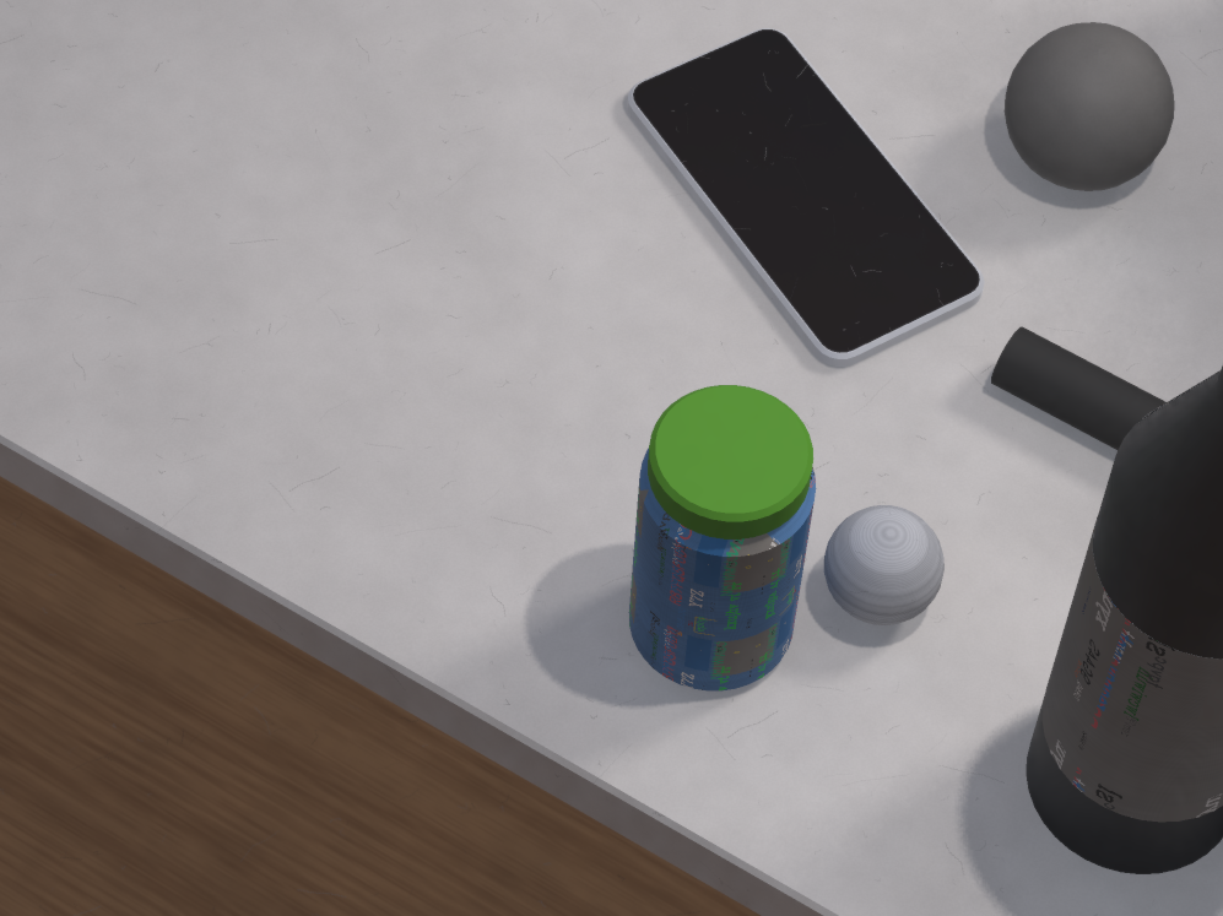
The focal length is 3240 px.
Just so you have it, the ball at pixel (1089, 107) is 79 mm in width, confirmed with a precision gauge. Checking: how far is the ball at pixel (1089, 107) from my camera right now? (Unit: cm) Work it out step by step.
Physical size ≈ 7.9 cm (your figure)
Endpoints: (1005, 106), (1173, 106)
Size in pixels = 1173 − 1005 = 168 px
Depth = focal length × physical size ÷ size in pixels = 3240 × 7.9 ÷ 168 = 152.4 cm
